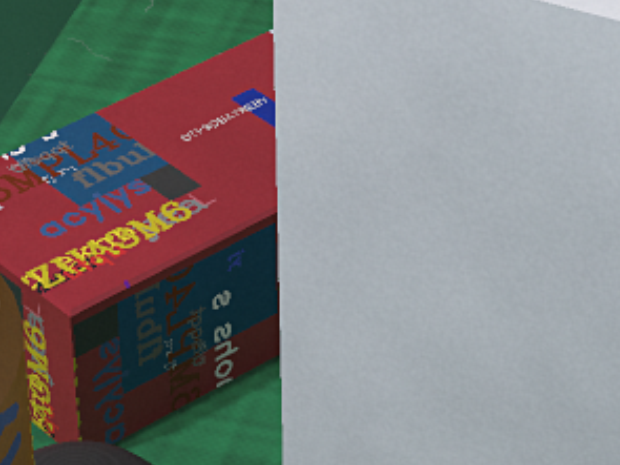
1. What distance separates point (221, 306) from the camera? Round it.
56 cm
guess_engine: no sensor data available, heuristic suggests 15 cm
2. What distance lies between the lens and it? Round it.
56 cm
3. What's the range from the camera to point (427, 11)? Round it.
37 cm
